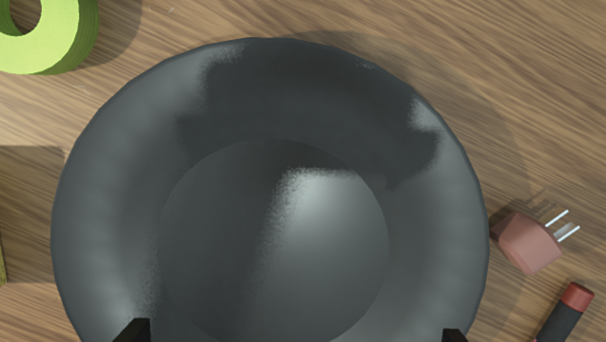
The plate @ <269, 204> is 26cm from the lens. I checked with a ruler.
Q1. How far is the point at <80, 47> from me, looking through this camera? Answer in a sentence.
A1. The distance from the camera to the point at <80, 47> is 23cm.

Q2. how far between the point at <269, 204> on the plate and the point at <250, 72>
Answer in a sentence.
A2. A straight line from the point at <269, 204> on the plate to the point at <250, 72> would be 9cm long.

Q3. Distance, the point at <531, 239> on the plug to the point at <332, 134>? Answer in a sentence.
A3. Taking depth into account, the point at <531, 239> on the plug and the point at <332, 134> are 15cm apart.

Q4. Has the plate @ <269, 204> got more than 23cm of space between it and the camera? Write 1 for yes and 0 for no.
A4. 1

